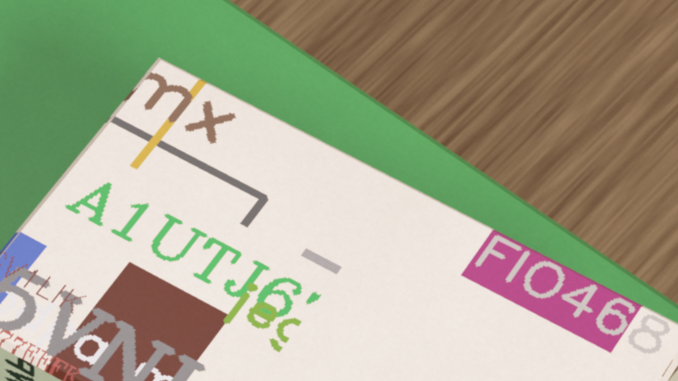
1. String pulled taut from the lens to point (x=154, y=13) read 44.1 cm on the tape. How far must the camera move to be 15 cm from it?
29.1 cm
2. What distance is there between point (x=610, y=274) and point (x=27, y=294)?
8.8 cm
